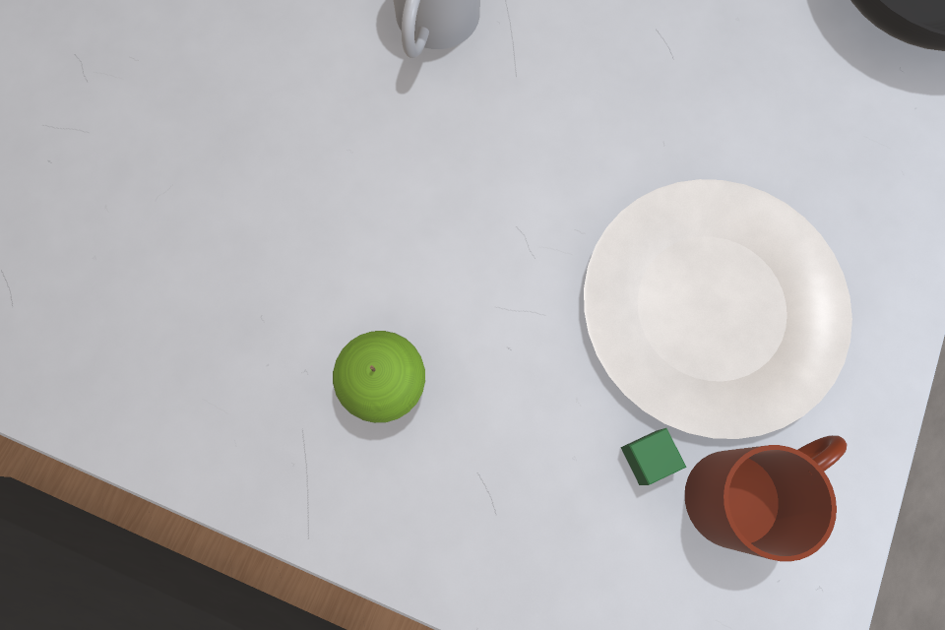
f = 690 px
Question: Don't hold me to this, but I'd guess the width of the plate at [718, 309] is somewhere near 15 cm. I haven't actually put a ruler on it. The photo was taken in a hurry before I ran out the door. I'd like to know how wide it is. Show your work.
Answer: Distance ≈ 51.0 cm
Opposite edges: (620, 212), (814, 406)
Apparent size = sqrt((814 - 620)^2 + (406 - 212)^2) = 274 px
Actual size = distance * apparent size / focal length = 51.0 * 274 / 690 = 20.3 cm
